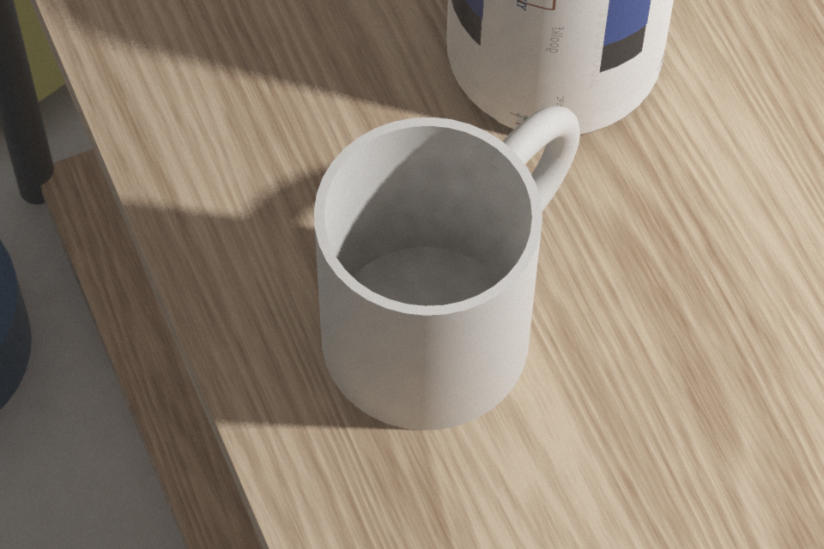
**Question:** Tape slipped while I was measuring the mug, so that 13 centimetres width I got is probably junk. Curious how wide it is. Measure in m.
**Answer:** 0.067

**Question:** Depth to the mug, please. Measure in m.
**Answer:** 0.783

